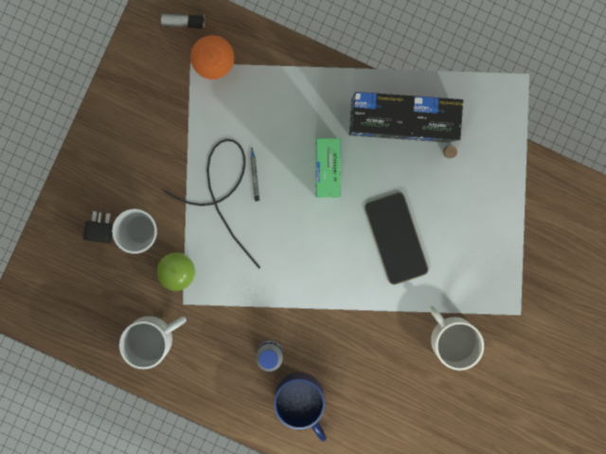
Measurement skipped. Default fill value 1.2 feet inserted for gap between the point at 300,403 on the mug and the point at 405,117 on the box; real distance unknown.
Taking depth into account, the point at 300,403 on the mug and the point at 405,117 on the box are 1.7 feet apart.
